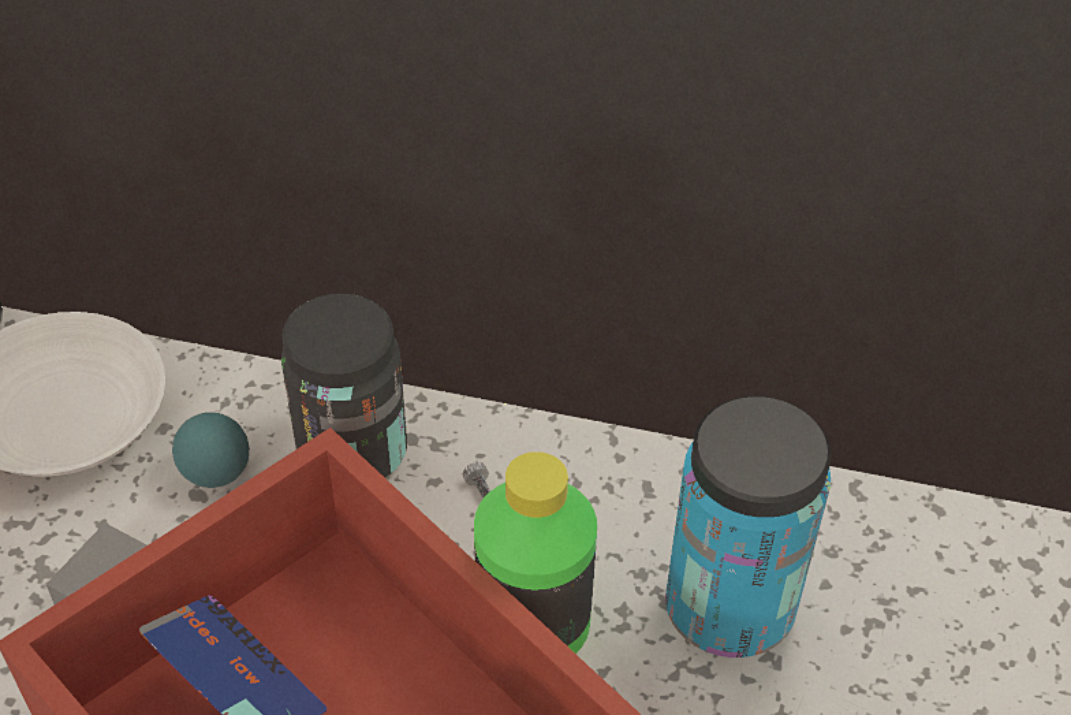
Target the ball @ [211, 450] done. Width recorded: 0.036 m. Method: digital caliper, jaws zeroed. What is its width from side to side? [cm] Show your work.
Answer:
True size = 3.6 cm, as given
So the width is 3.6 cm.
